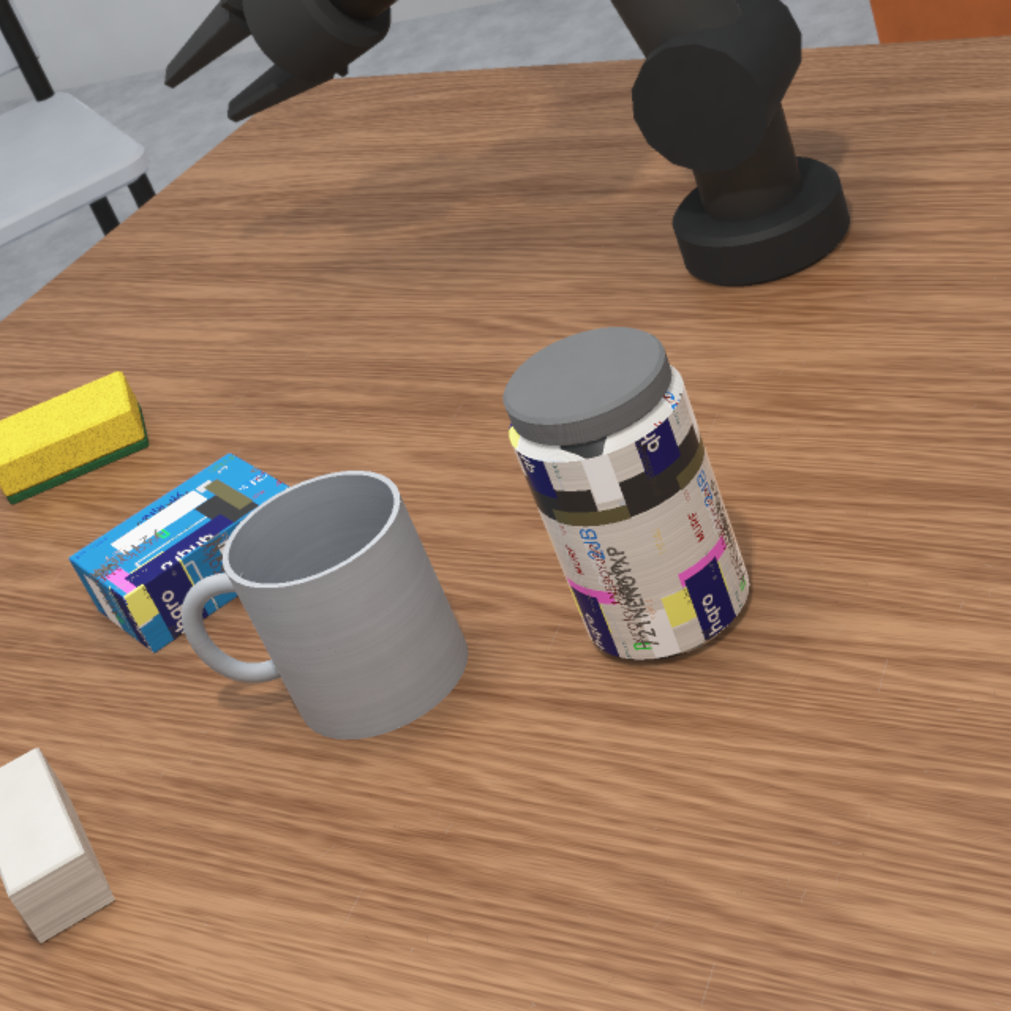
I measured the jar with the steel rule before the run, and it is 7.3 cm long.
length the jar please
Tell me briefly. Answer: 7.3 cm.
